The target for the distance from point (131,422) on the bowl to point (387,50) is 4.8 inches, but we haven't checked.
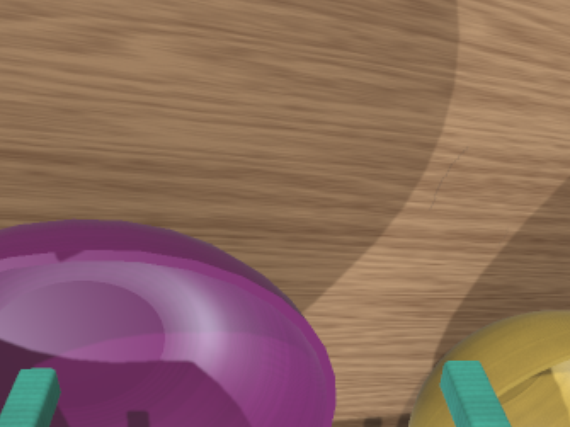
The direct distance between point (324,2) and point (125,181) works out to 3 inches.
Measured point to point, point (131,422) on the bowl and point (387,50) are 6.4 inches apart.
